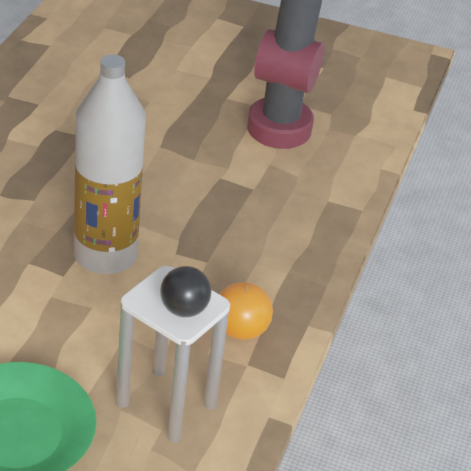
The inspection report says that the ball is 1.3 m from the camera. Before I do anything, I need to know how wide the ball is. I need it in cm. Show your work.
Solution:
Depth ~ 130.0 cm (from the question)
Opposite edges: (167, 273), (203, 309)
Apparent size = sqrt((203 - 167)**2 + (309 - 273)**2) = 51 px
Focal length ~ 1230 px
True size = depth * apparent size / focal length = 130.0 * 51 / 1230 = 5.4 cm
